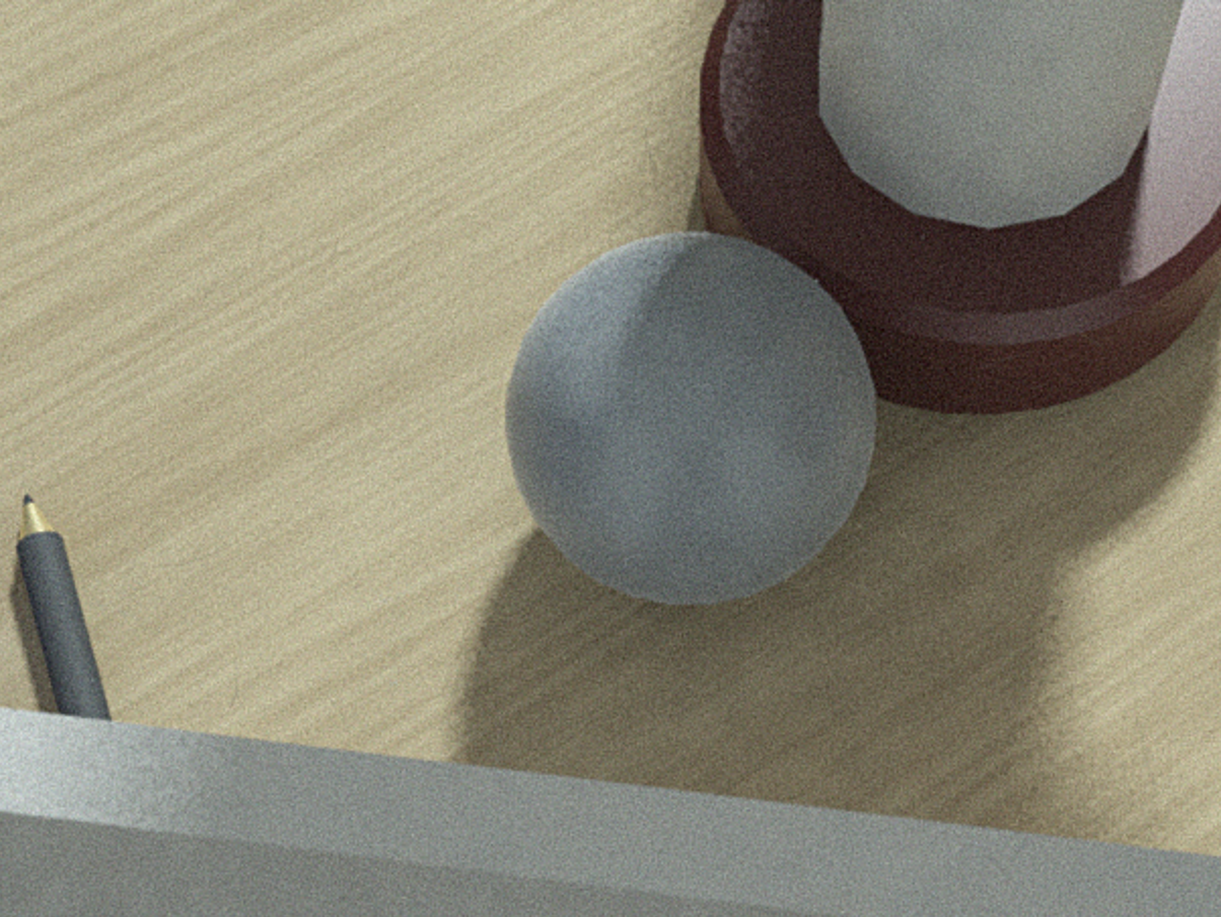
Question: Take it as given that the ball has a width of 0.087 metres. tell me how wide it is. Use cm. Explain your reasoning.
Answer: True span = 8.7 cm (from the question)
So the width is 8.7 cm.
